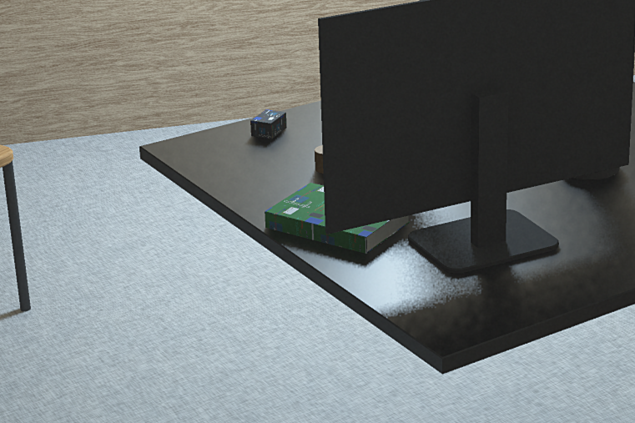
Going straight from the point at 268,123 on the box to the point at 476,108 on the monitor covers 0.69 metres.
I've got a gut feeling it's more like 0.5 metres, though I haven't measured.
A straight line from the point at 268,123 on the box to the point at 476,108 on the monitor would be 0.69 metres long.
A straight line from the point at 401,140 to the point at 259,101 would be 2.91 metres long.
